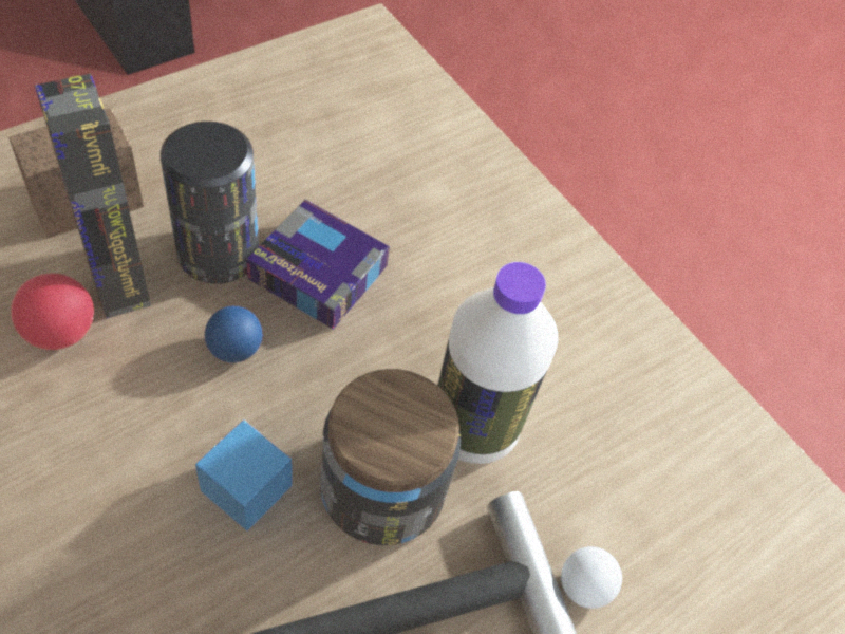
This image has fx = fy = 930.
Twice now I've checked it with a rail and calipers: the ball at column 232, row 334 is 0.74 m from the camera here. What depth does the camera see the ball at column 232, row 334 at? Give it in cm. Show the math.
Distance from the camera ≈ 74.0 cm, as given
No estimate is needed, so the answer is 74.0 cm.
